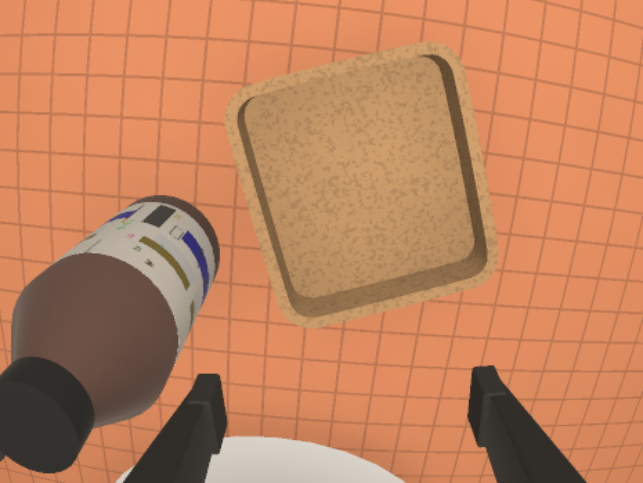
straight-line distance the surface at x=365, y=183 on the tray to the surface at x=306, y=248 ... 4.2 centimetres
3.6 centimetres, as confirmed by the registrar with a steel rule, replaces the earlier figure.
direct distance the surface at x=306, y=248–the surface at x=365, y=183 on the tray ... 3.6 centimetres
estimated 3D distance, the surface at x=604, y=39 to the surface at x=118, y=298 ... 21 centimetres
